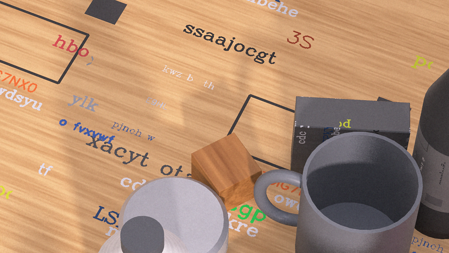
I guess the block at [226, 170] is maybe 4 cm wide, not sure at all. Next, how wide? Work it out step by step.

Depth ≈ 128.6 cm
Opposite edges: (208, 186), (250, 155)
Apparent size = √((250 − 208)² + (186 − 155)²) = 52 px
Focal length ≈ 1640 px
Real size = depth × apparent size / focal length = 128.6 × 52 / 1640 = 4.1 cm
